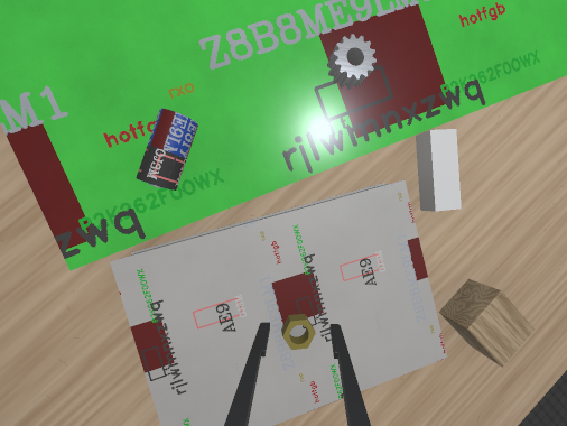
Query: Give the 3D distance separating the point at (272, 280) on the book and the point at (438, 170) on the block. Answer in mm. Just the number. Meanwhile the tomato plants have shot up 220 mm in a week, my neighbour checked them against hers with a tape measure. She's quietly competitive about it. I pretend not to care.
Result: 154
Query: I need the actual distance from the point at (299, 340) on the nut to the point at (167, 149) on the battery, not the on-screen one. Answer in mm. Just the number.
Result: 155
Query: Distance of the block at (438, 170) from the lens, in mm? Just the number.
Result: 217
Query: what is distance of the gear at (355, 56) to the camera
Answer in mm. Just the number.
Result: 214
